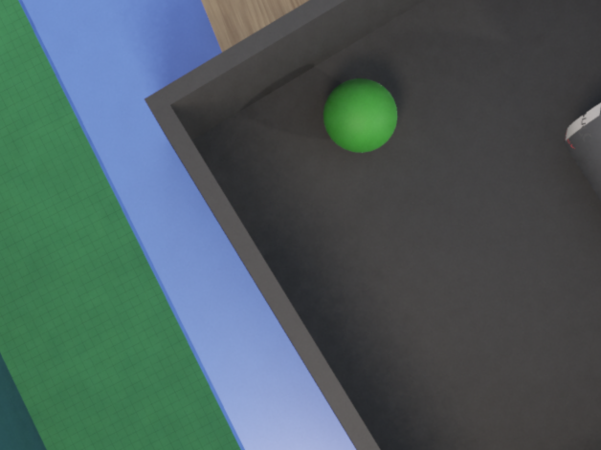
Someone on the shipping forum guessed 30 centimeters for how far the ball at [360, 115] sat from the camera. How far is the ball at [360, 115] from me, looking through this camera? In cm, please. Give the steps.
Real size ~ 4.2 cm
Endpoints: (323, 115), (396, 115)
Size in the image = 396 - 323 = 73 px
Focal length ~ 2160 px
Depth = focal length * real size / size in the image = 2160 * 4.2 / 73 = 124.3 cm
